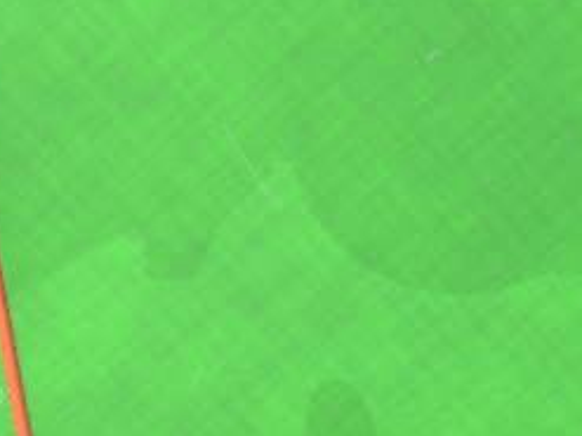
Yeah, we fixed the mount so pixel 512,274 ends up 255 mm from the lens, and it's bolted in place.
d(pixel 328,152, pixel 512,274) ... 58 mm
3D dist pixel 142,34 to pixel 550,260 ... 120 mm
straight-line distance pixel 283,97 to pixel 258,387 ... 77 mm
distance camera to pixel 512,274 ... 255 mm
